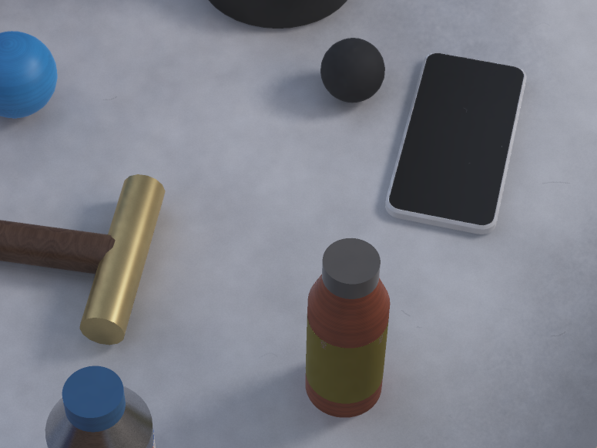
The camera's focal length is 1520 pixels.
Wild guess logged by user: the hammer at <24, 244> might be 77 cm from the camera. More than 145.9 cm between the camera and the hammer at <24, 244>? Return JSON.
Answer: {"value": false}
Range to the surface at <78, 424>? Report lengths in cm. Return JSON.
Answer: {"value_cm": 74.3}
